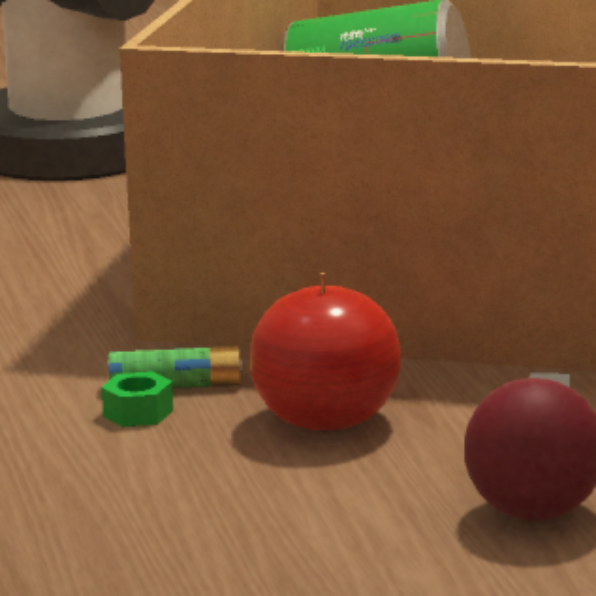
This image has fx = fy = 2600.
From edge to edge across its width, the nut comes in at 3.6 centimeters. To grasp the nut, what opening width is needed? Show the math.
Actual size = 3.6 cm (from the question)
So the width is 3.6 cm.
